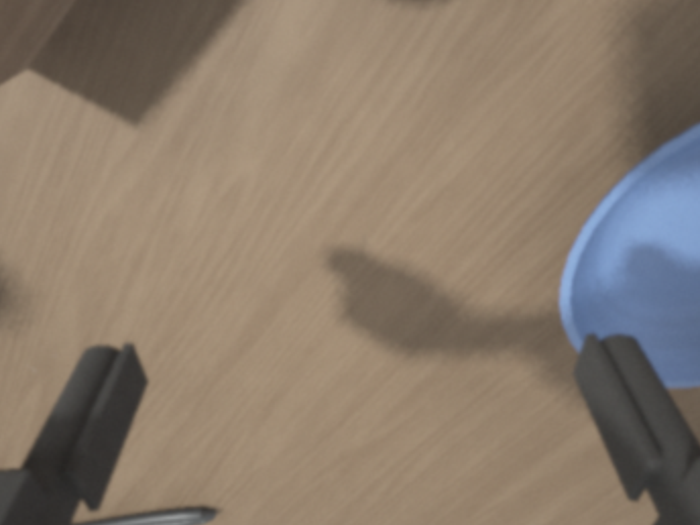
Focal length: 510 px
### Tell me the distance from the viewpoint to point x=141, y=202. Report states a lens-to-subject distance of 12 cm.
12 cm

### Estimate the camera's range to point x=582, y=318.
12.8 cm

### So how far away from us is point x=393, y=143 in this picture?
11.3 cm

